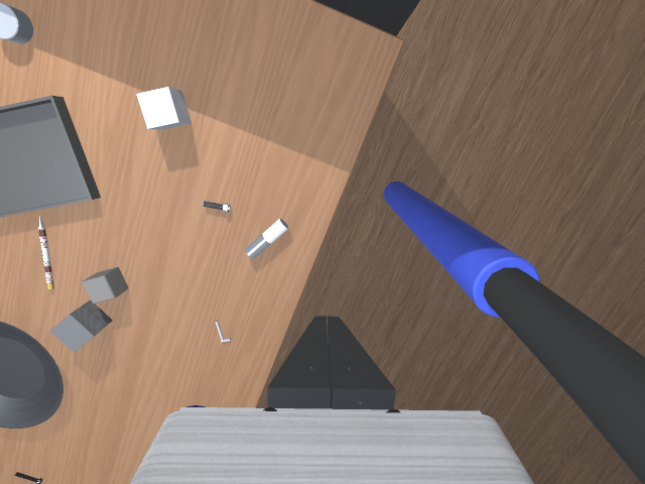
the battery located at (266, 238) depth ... 46 centimeters
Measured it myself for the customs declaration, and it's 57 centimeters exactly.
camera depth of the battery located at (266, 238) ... 57 centimeters
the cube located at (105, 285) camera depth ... 58 centimeters
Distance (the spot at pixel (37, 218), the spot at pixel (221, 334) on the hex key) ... 37 centimeters
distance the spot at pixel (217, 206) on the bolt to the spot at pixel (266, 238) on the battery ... 10 centimeters
